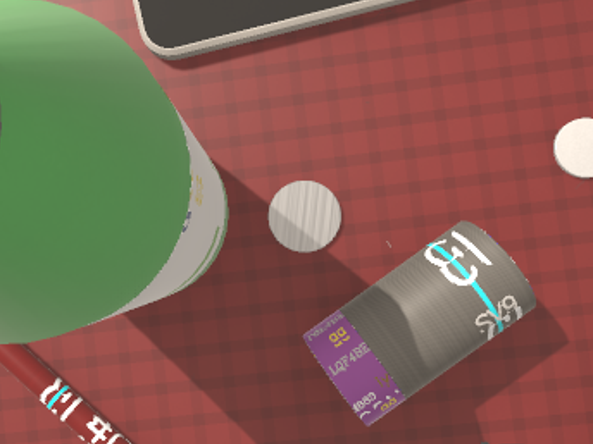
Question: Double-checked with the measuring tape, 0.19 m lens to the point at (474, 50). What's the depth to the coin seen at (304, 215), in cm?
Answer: 18.4 centimetres

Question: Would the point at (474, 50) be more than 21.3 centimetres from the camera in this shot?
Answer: nope

